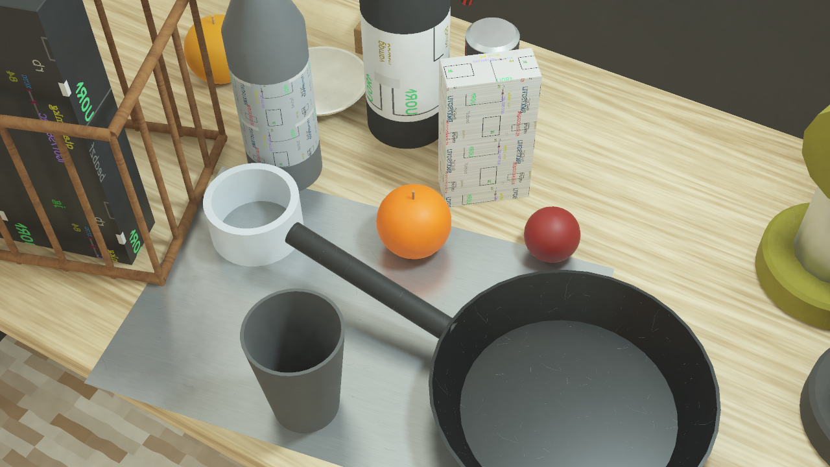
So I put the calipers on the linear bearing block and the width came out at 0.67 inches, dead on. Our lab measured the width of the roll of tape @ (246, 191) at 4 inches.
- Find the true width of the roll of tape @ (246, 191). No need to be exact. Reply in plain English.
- The width across the roll of tape @ (246, 191) works out to 4 inches.
